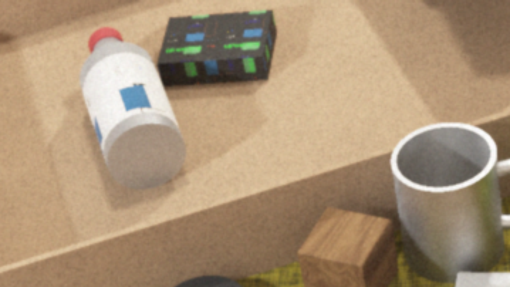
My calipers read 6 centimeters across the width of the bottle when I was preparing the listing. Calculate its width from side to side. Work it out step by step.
Physical span = 6.0 cm, as given
There's nothing to calculate: the width is 6.0 cm.
